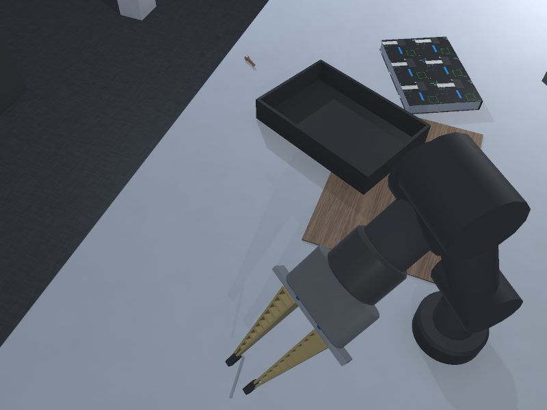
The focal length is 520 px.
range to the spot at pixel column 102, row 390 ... 62.6cm.
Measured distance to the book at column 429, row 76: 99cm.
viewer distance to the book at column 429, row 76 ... 99cm.
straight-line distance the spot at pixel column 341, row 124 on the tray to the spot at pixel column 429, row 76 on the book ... 21.6cm.
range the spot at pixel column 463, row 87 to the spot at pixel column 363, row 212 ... 35.8cm.
